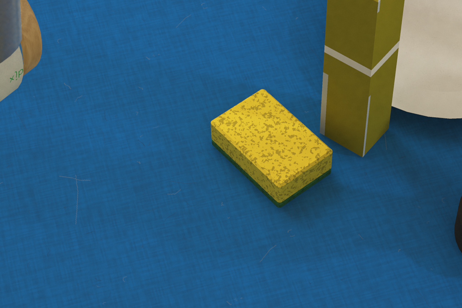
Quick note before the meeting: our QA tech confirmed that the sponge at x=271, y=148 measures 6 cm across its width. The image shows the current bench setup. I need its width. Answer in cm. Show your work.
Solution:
Real size = 6.0 cm (your figure)
Answer: 6.0 cm
